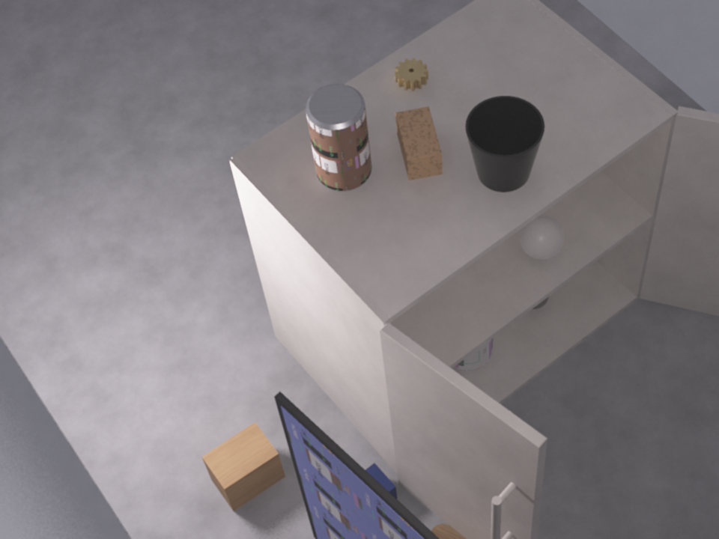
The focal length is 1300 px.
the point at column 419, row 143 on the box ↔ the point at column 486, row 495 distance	1.4 feet
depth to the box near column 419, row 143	4.9 feet
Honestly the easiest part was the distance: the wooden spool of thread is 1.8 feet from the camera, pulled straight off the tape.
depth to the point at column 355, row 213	4.9 feet
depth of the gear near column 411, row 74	5.2 feet
